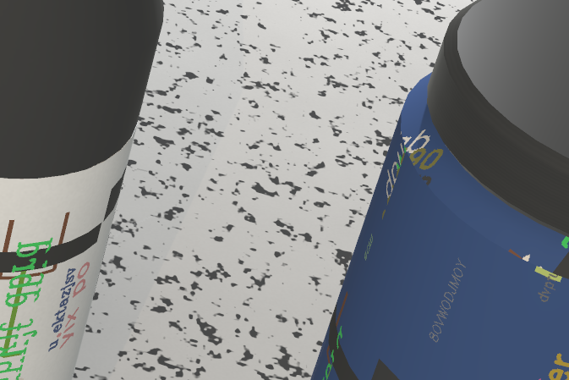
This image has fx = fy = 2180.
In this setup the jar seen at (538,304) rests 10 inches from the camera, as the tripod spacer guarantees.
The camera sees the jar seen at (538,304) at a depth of 10 inches.
